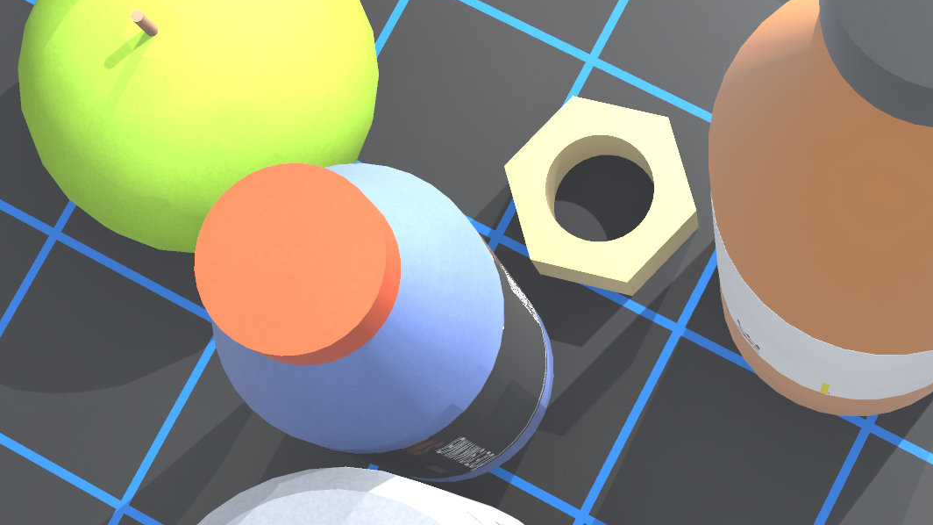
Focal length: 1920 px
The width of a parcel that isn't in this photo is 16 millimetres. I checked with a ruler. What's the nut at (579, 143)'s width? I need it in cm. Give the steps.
Depth: about 42.8 cm
Edges: (520, 220), (684, 171)
Apparent size = sqrt((684 - 520)^2 + (220 - 171)^2) = 171 px
Actual size = depth * apparent size / focal length = 42.8 * 171 / 1920 = 3.8 cm
